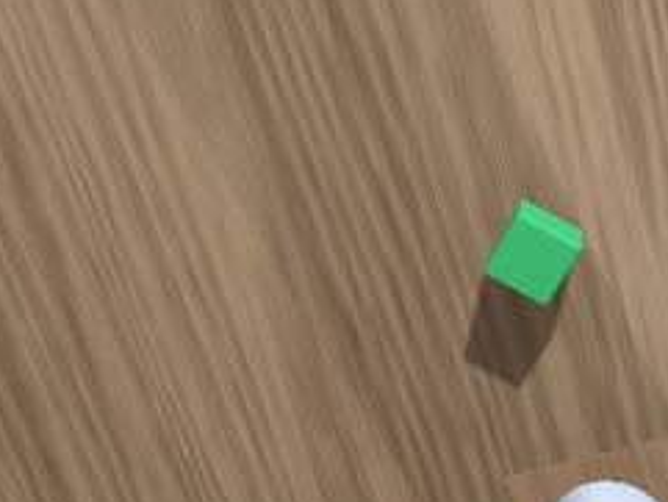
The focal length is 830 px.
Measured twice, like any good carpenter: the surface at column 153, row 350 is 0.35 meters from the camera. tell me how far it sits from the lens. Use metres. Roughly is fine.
0.35 meters
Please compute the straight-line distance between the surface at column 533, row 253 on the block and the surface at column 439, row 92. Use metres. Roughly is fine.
0.07 meters
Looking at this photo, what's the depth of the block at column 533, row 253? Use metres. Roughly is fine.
0.27 meters
